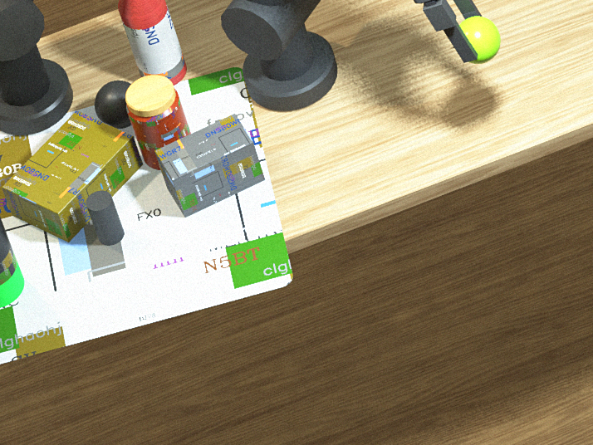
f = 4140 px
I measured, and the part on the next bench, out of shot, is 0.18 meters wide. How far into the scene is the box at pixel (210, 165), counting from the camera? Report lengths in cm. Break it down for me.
Actual size ≈ 12.8 cm
Edges: (166, 186), (253, 145)
Size in pixels = √((253 − 166)² + (186 − 145)²) = 96 px
Distance = focal length × actual size ÷ size in pixels = 4140 × 12.8 ÷ 96 = 552.0 cm
